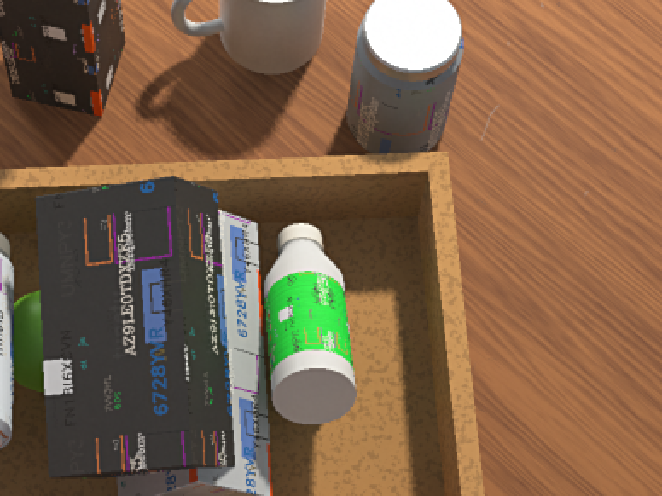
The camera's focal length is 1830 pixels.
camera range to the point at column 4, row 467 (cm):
118
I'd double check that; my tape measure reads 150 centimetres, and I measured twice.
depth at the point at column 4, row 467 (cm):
150
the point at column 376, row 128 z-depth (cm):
158
